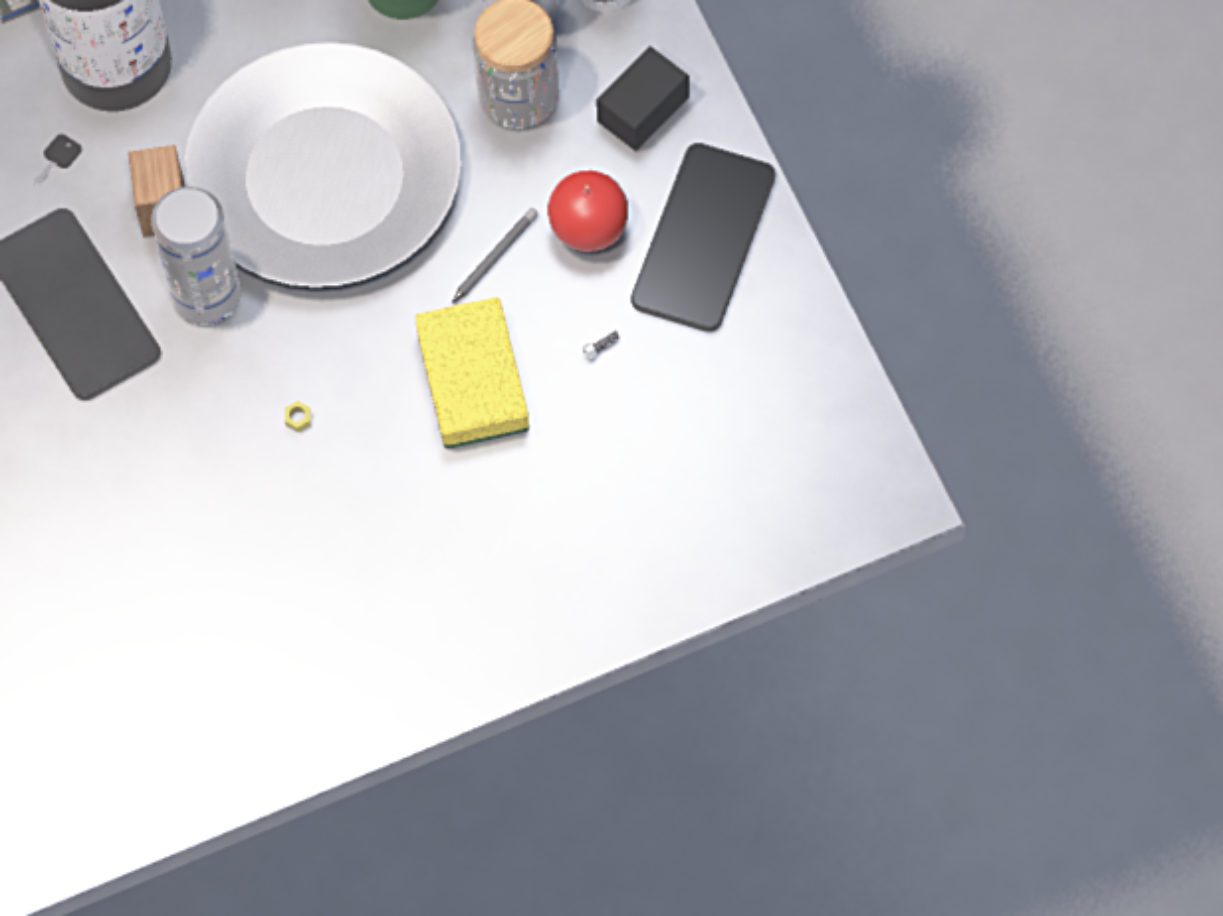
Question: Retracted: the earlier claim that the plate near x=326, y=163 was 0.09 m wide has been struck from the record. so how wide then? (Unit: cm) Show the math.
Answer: Depth ≈ 304.3 cm
Endpoints: (226, 226), (433, 90)
Span in pixels = sqrt((433 - 226)^2 + (226 - 90)^2) = 248 px
Focal length ≈ 3930 px
Physical span = depth * span in pixels / focal length = 304.3 * 248 / 3930 = 19.2 cm
